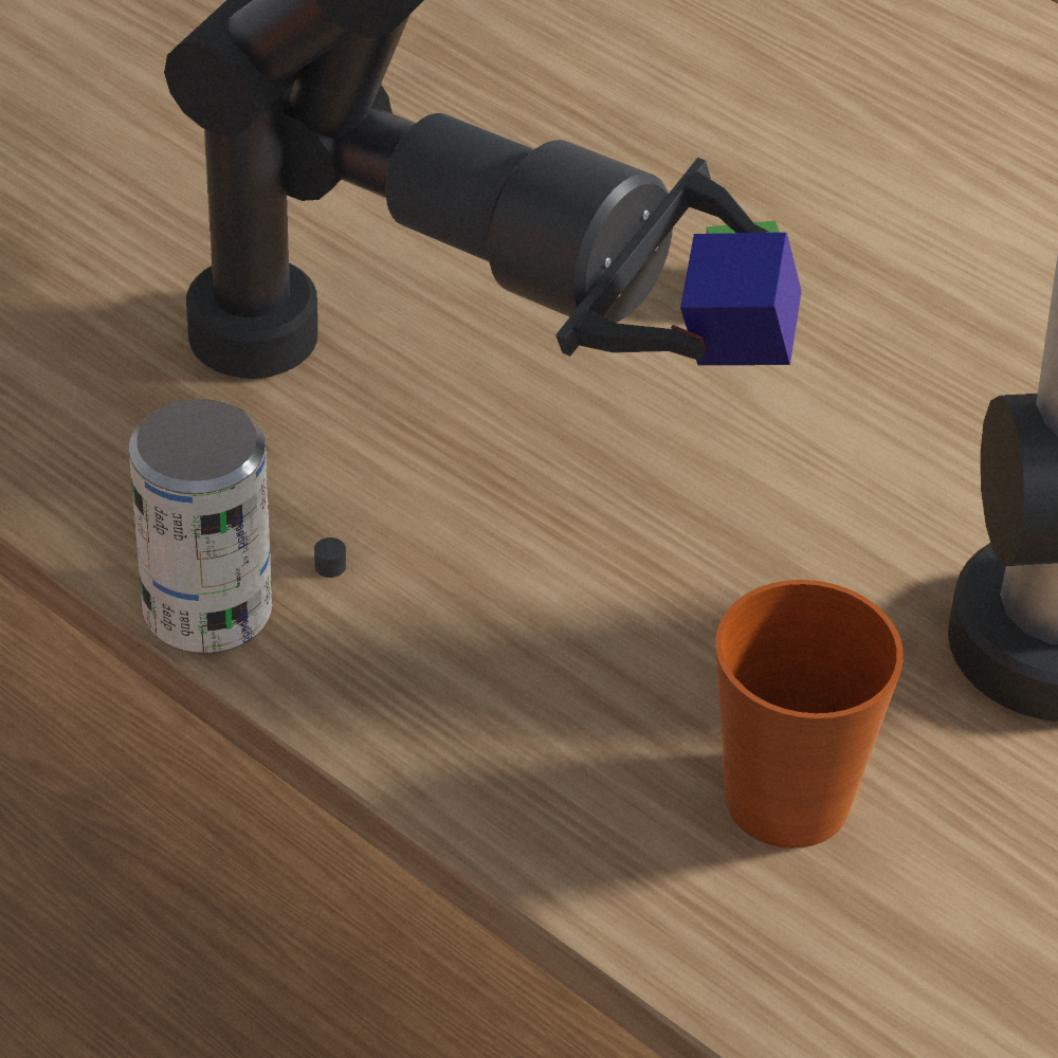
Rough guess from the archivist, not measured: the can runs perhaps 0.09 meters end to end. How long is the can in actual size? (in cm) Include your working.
Depth ≈ 151.0 cm
Edges: (194, 399), (209, 653)
Size in the image = √((209 − 194)² + (653 − 399)²) = 254 px
Focal length ≈ 3040 px
Physical size = depth × size in the image / focal length = 151.0 × 254 / 3040 = 12.6 cm
